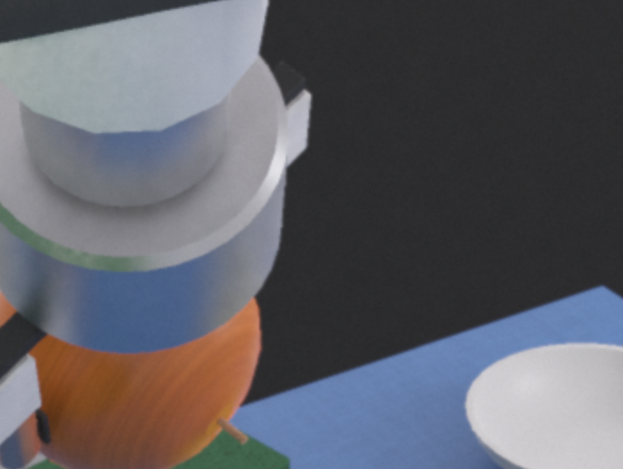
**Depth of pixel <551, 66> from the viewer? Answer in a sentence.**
The camera is 229.6 centimetres from pixel <551, 66>.

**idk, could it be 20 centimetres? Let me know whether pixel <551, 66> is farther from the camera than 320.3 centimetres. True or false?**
false

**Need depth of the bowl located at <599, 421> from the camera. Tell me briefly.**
Somewhere near 88.6 centimetres.

